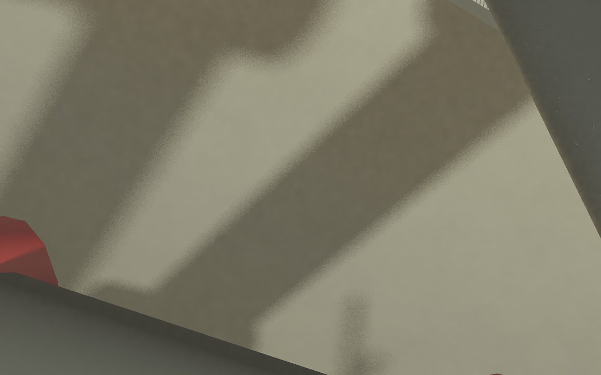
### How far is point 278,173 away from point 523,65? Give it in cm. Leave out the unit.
64.2

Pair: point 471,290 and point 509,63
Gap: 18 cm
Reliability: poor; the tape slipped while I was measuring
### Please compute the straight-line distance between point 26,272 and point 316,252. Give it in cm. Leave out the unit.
86.3

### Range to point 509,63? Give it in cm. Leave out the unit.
135.9

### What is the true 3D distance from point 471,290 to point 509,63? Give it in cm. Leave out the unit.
31.3

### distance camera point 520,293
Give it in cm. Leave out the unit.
157.2

